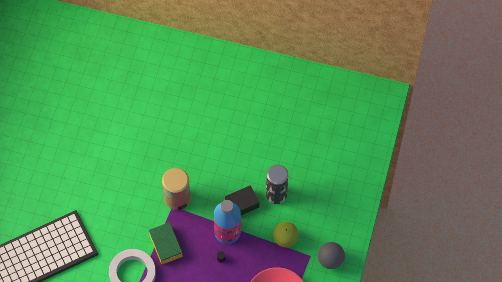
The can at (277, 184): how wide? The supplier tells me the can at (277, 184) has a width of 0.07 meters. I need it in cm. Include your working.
Actual span = 7.0 cm (from the question)
Answer: 7.0 cm
